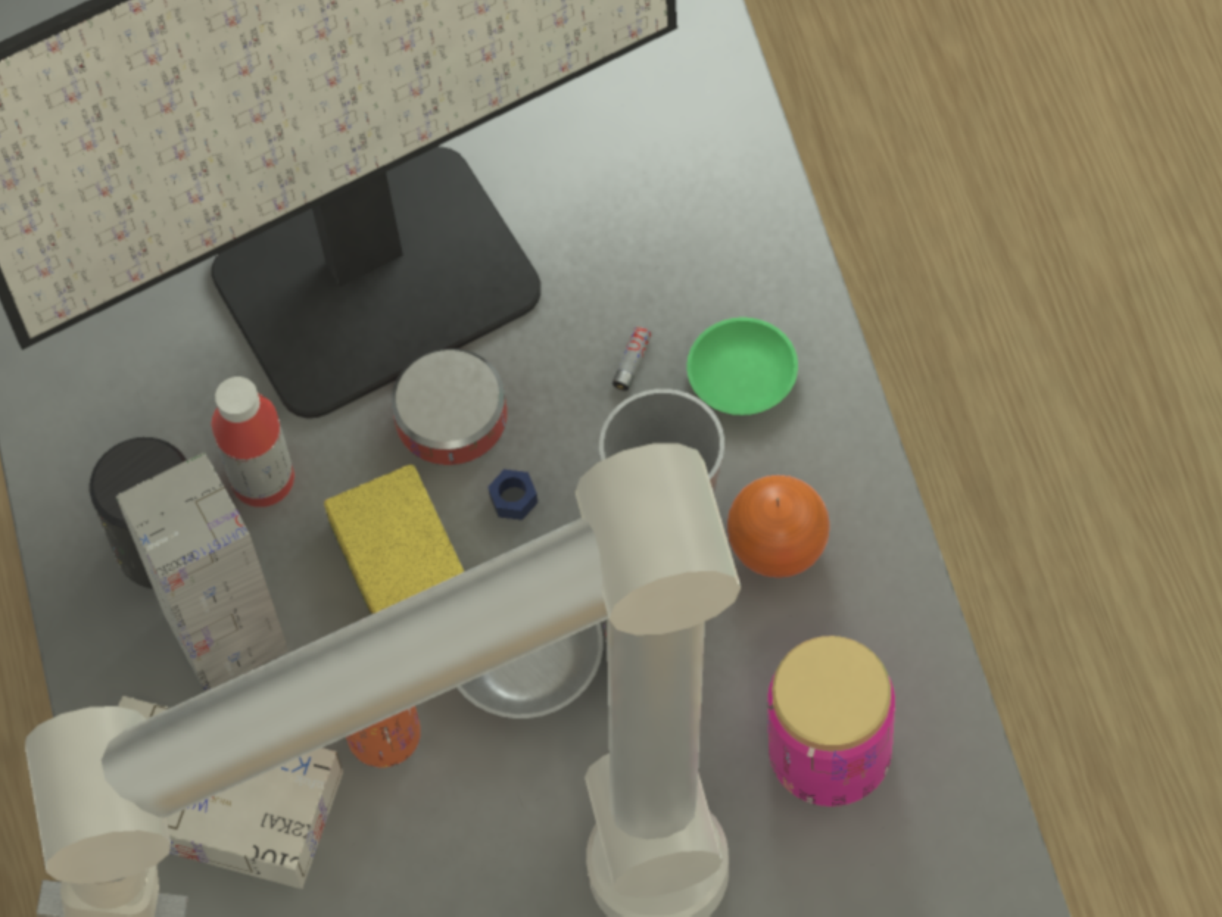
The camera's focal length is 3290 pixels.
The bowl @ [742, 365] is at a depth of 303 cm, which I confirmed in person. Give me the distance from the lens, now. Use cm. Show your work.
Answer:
Distance from the camera ≈ 303.0 cm (given)
No estimate is needed, so the answer is 303.0 cm.
